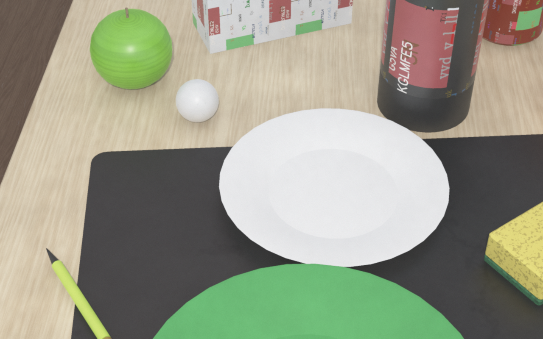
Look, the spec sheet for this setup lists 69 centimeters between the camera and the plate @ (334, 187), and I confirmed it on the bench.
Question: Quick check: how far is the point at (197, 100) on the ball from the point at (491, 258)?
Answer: ~24.9 centimeters.

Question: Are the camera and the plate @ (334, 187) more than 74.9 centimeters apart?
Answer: No.

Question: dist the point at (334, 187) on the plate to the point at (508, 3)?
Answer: ~23.7 centimeters.

